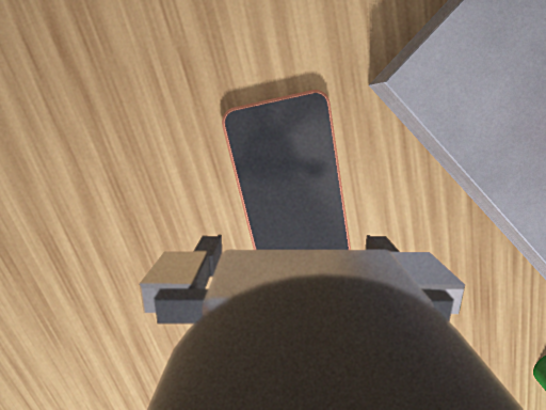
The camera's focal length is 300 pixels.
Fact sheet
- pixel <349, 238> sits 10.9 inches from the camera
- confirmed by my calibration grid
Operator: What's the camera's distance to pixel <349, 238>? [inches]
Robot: 10.9 inches
